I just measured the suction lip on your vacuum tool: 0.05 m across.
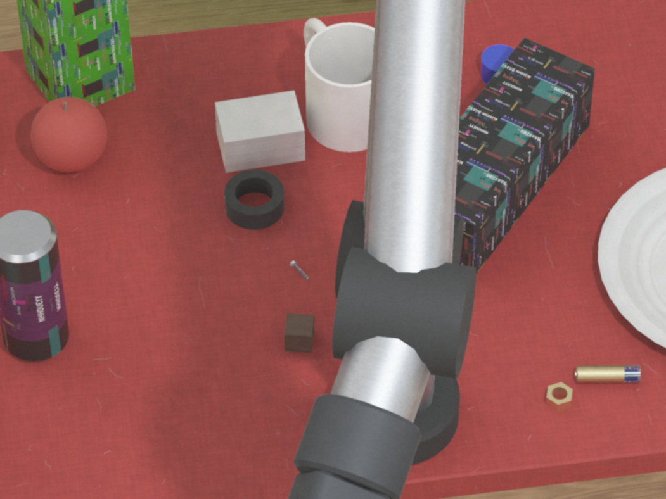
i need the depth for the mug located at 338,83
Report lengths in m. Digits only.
2.42
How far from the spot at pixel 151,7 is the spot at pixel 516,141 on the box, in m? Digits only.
1.28
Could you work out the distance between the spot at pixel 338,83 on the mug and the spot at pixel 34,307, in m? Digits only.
0.38
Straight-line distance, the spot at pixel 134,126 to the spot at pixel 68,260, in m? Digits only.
0.15
